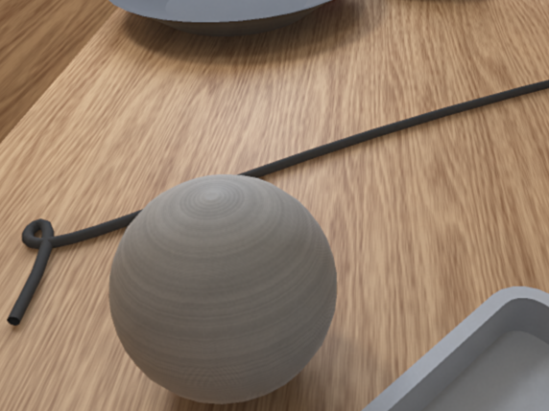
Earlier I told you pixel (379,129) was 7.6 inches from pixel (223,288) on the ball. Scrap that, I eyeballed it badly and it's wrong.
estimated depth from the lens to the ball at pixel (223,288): 6.6 inches
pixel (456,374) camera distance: 8 inches
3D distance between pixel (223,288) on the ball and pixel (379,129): 6.9 inches
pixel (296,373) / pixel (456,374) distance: 2 inches
